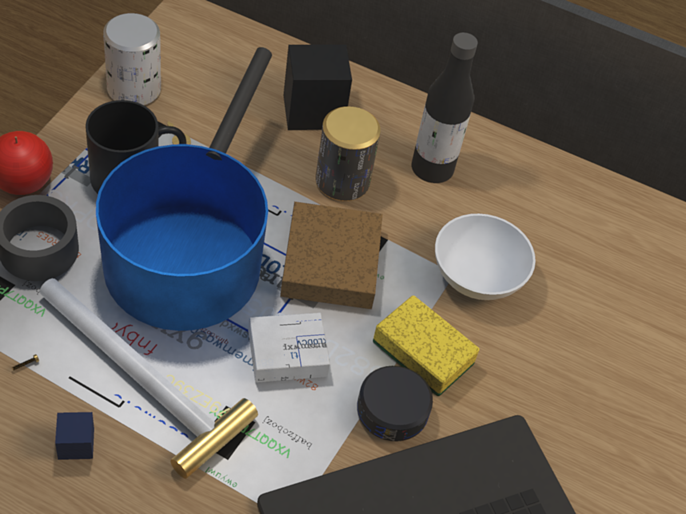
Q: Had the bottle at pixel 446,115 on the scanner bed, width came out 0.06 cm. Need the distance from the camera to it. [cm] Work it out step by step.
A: 0.06 cm can't be right, so I'll go by the picture.
Real size ≈ 5.8 cm
Opposite edges: (426, 102), (470, 113)
Size in pixels = √((470 − 426)² + (113 − 102)²) = 45 px
Focal length ≈ 1170 px
Depth = focal length × real size / size in pixels = 1170 × 5.8 / 45 = 150.8 cm
